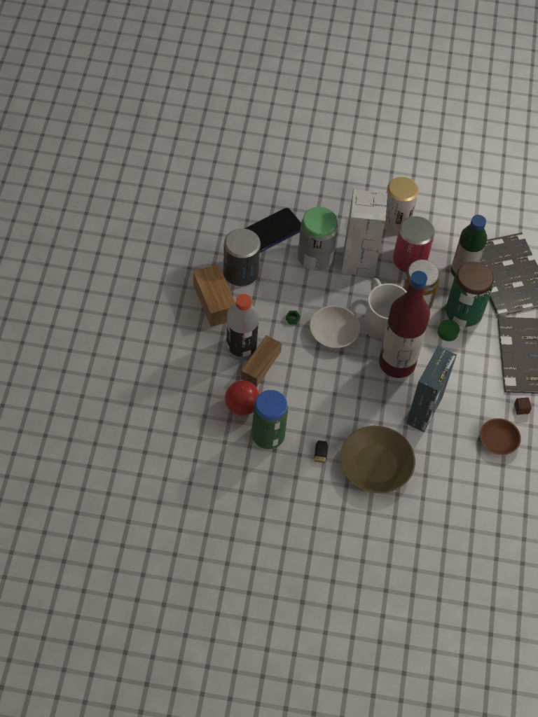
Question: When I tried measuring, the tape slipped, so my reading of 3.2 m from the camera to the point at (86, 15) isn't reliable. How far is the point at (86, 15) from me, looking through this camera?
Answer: 3.04 m

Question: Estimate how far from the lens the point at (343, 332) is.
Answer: 2.59 m

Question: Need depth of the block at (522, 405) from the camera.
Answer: 2.5 m

